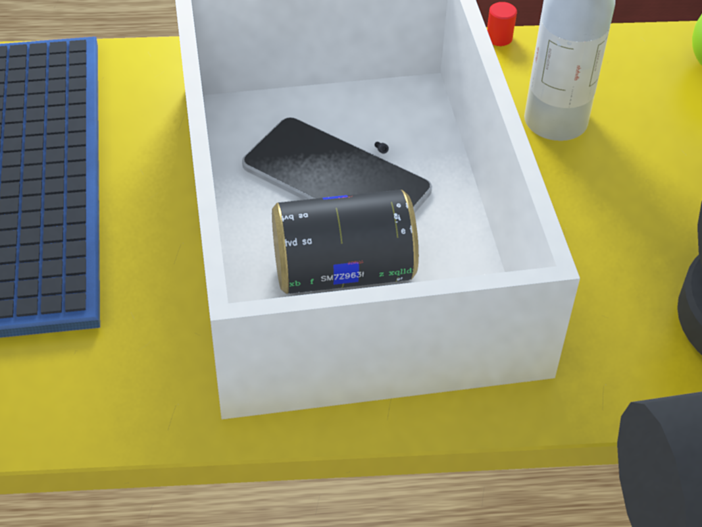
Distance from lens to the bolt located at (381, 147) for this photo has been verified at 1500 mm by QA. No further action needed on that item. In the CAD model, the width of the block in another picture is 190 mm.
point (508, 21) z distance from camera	1643 mm
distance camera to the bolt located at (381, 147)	1500 mm
